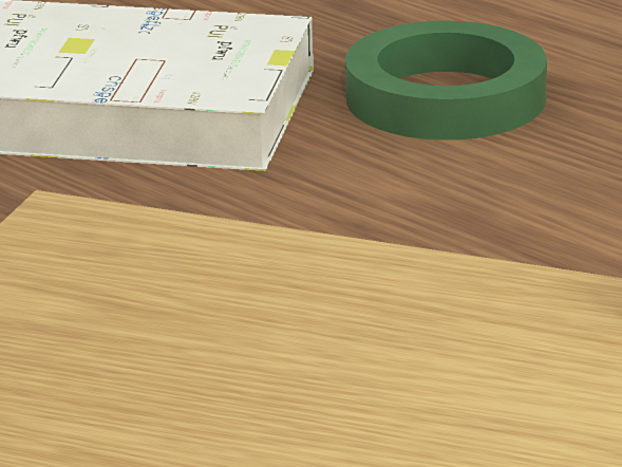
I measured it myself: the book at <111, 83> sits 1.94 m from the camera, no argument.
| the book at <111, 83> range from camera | 1.94 m. |
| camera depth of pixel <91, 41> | 2.01 m. |
